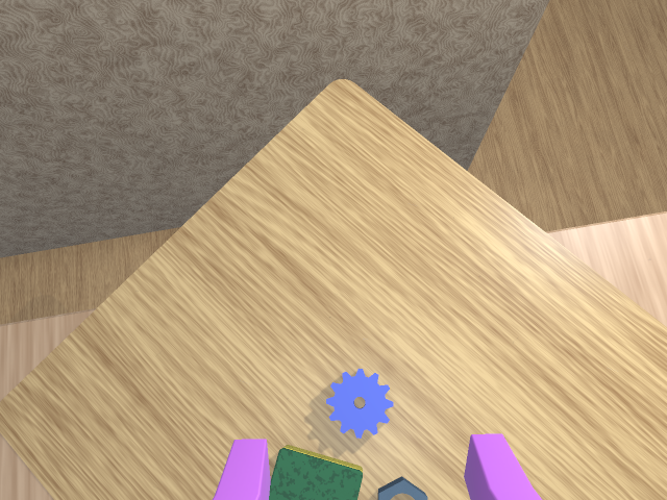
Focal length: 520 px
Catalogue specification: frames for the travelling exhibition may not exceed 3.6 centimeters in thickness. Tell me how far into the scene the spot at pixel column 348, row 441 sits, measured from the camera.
36.7 centimeters
